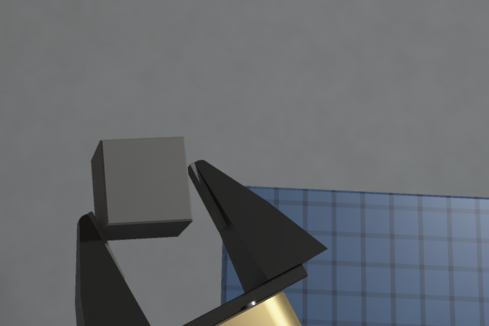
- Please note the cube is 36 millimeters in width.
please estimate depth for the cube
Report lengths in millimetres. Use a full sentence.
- The z-distance from the camera to the cube is 407 millimeters.
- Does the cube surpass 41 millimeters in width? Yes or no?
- no
